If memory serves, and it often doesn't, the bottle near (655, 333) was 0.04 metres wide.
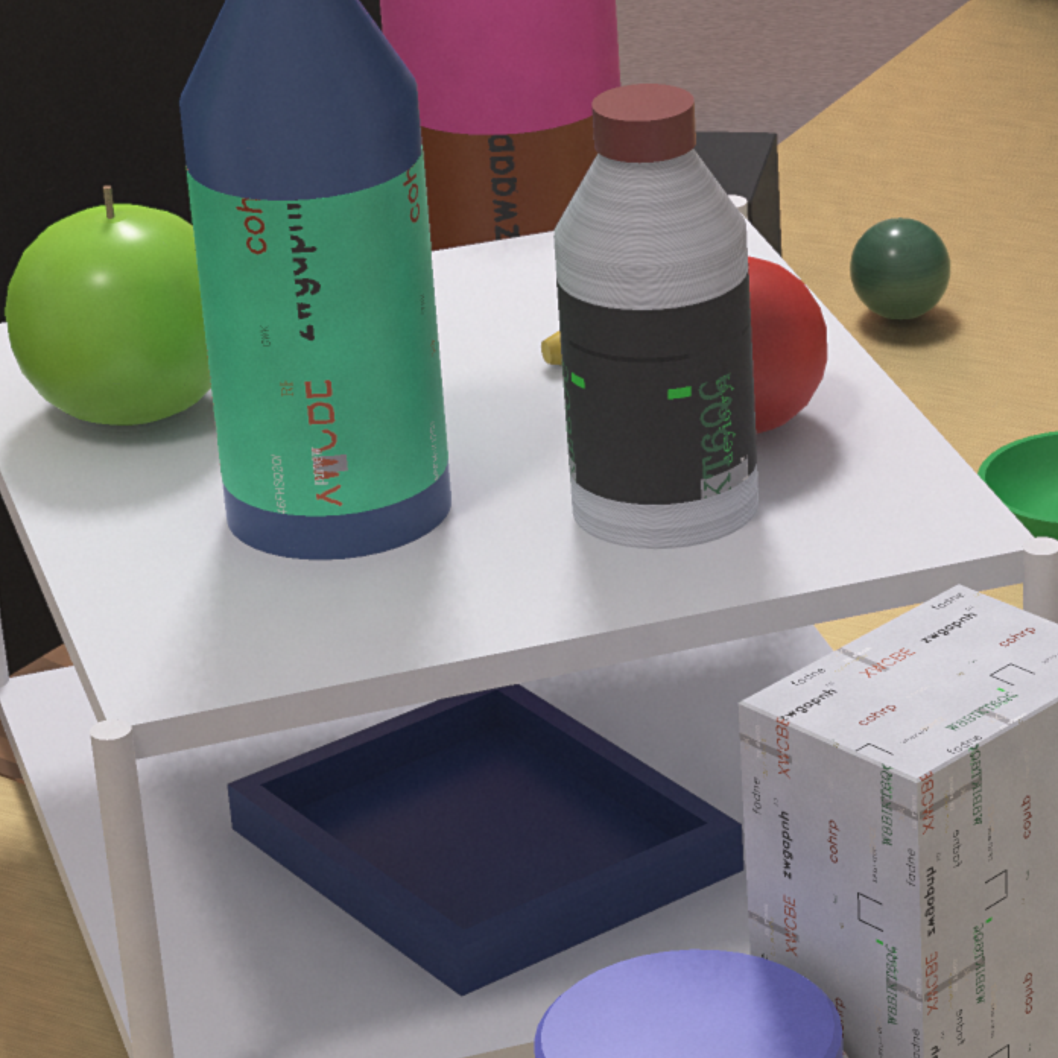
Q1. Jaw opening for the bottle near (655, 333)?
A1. Roughly 0.06 metres

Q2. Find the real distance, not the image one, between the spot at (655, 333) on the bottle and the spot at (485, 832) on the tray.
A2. Roughly 0.22 metres

